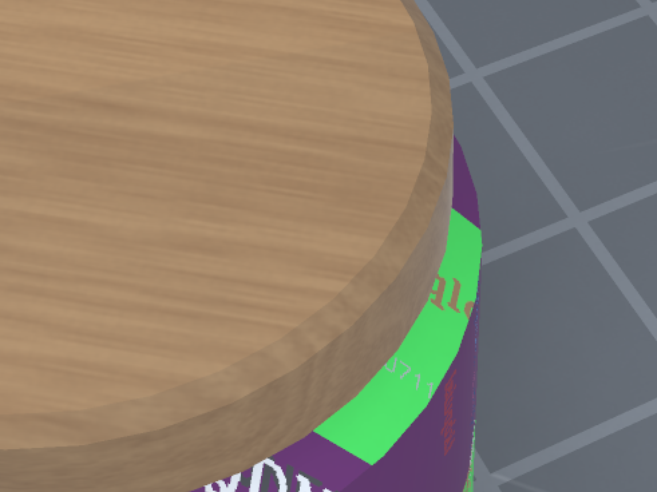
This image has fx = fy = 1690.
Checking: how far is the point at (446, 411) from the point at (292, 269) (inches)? 1.2
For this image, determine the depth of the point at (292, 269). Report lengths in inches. 5.6
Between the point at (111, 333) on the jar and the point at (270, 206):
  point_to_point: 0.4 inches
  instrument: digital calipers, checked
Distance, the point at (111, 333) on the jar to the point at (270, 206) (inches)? 0.4
